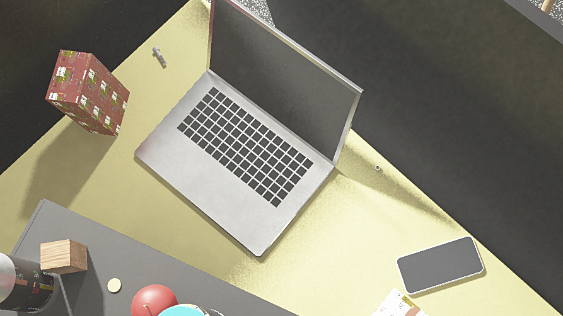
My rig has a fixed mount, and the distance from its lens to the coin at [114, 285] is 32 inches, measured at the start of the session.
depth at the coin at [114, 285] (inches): 32
